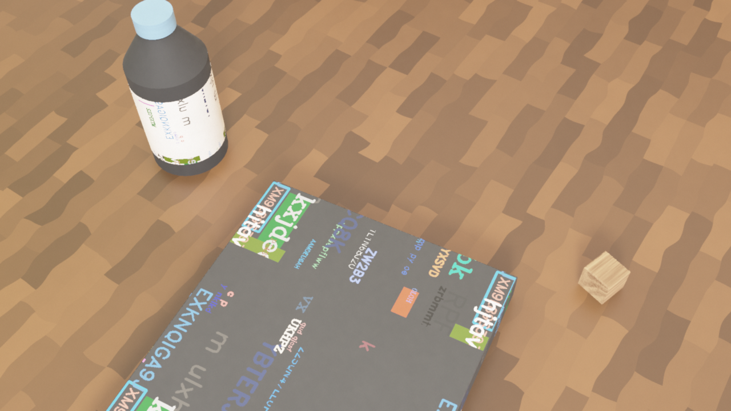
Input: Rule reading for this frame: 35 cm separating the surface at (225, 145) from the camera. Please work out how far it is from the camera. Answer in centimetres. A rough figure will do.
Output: 35
